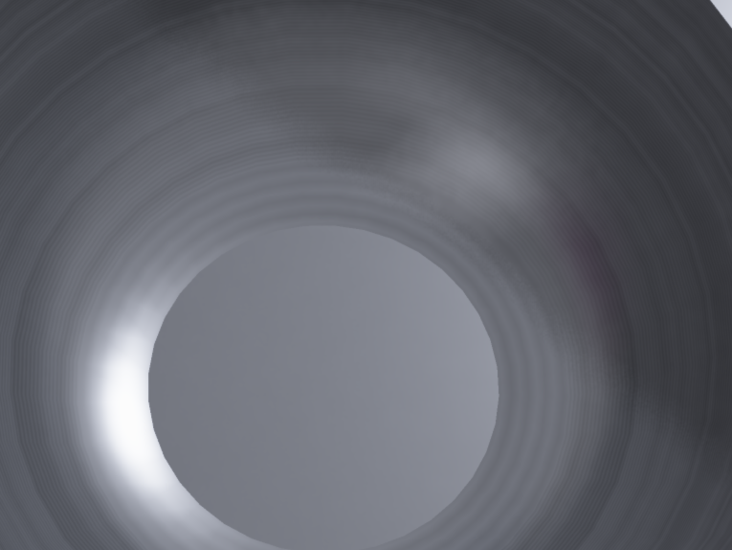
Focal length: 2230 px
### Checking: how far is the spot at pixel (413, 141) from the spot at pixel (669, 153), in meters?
About 0.042 metres

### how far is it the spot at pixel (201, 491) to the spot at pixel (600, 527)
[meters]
About 0.059 metres

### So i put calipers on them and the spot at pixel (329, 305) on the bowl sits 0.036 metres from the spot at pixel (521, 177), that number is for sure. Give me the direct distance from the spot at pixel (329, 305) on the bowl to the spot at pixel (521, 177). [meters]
0.036 metres

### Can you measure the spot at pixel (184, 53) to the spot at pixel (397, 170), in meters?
About 0.039 metres

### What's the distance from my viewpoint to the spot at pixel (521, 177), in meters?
About 0.348 metres

